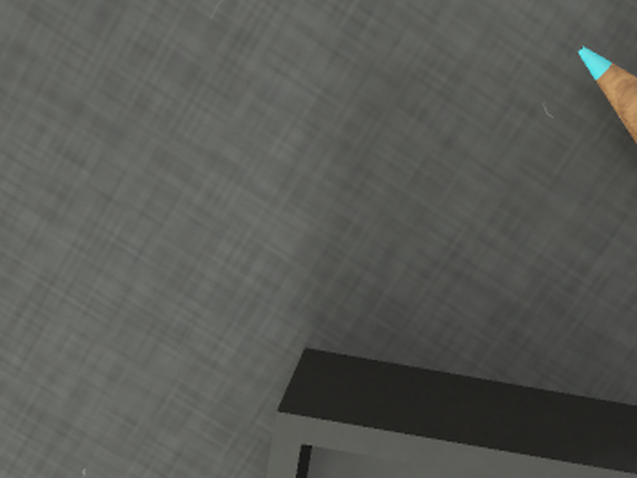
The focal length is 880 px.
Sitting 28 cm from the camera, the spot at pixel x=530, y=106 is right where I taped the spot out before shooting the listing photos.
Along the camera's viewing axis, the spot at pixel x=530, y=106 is 28 cm out.
